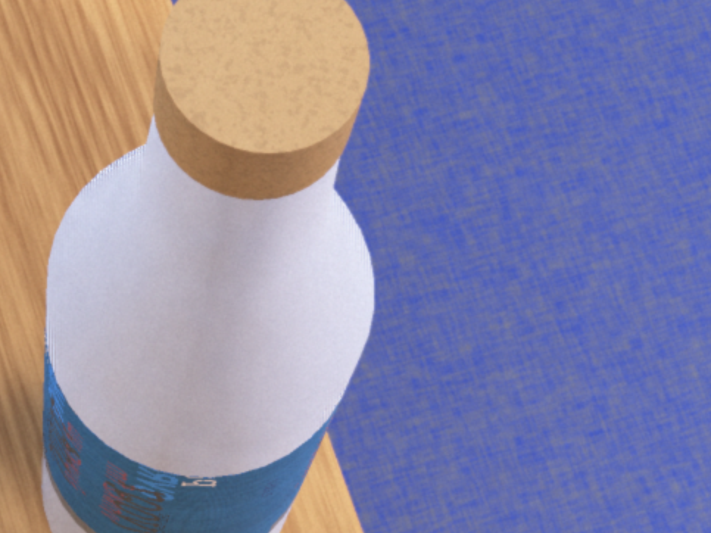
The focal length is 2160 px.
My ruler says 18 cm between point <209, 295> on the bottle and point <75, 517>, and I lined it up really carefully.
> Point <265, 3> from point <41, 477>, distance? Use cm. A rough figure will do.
30 cm.
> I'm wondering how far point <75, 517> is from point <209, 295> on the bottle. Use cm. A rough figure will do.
18 cm.
